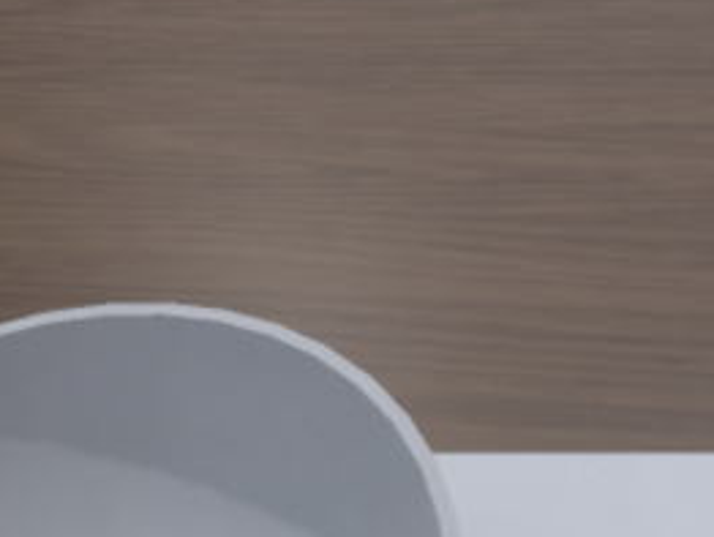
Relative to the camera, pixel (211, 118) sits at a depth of 37.8 cm.
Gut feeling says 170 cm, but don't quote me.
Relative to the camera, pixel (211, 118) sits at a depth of 37.8 cm.
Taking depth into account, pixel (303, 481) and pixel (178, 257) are 11.4 cm apart.
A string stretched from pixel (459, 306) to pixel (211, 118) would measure 12.1 cm.
